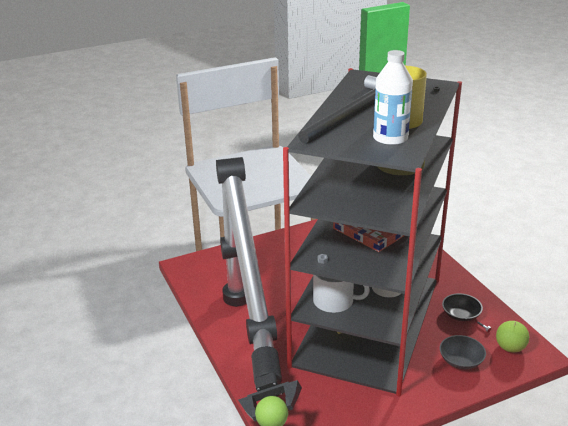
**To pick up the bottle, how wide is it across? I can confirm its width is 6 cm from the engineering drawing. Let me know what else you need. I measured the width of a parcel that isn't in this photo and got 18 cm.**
6 cm.

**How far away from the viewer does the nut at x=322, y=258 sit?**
143 cm.

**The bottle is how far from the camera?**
126 cm.

